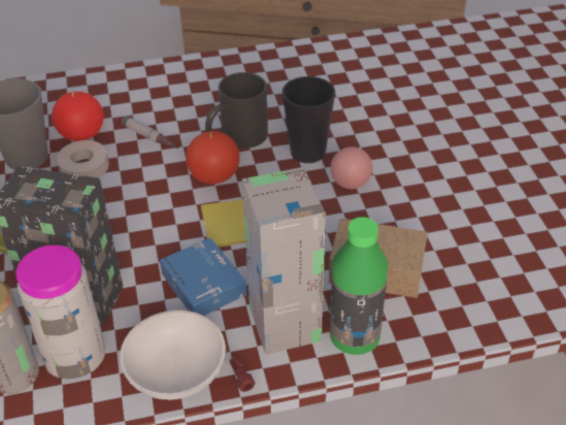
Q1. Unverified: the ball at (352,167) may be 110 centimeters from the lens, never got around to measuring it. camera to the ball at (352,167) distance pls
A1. About 110.6 centimeters.

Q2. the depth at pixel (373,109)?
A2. About 127.4 centimeters.

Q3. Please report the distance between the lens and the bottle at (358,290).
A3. About 87 centimeters.

